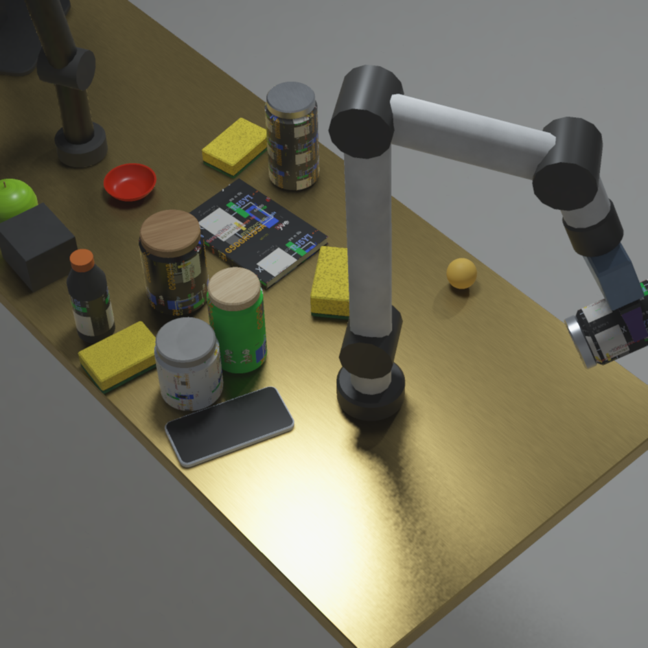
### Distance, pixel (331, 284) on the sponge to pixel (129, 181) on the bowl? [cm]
40

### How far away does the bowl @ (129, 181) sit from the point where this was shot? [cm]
215

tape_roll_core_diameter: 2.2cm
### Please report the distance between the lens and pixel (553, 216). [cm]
342

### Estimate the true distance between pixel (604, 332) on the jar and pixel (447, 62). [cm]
230

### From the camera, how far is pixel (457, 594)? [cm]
167

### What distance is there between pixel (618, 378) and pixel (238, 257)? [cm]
56

